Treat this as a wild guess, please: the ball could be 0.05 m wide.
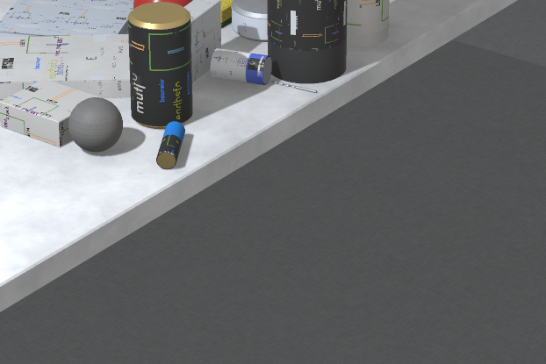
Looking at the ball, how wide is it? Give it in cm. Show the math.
Distance from the camera ≈ 238.3 cm
Endpoints: (68, 124), (122, 124)
Apparent size = 122 − 68 = 54 px
Focal length ≈ 2310 px
Real size = distance from the camera × apparent size ÷ focal length = 238.3 × 54 ÷ 2310 = 5.6 cm
